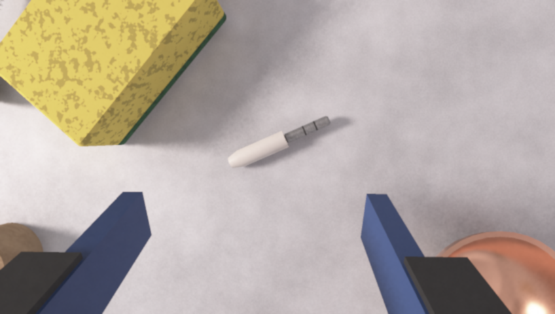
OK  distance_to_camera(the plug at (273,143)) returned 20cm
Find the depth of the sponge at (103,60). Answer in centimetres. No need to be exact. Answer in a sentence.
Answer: Measured from the camera, the sponge at (103,60) is 17cm away.
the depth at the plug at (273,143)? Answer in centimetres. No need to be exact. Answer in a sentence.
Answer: The camera sees the plug at (273,143) at a depth of 20cm.
